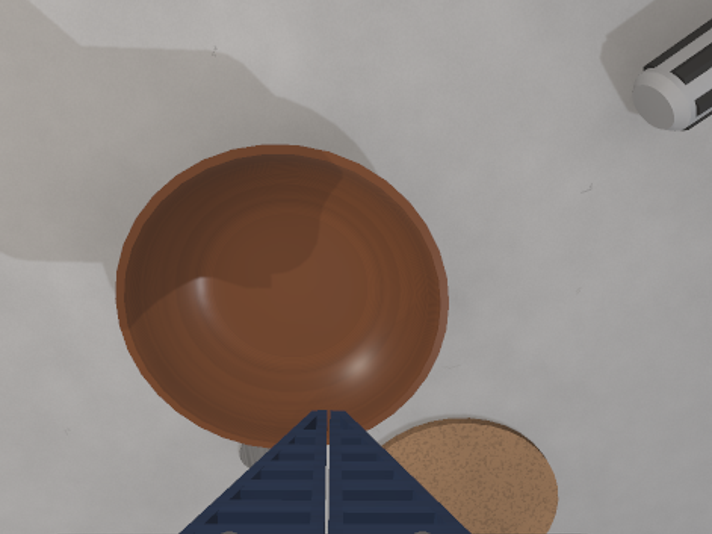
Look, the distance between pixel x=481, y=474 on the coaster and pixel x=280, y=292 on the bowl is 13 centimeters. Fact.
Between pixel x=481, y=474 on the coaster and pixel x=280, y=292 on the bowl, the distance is 13 centimeters.
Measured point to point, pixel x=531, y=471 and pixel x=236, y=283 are 16.3 centimeters apart.
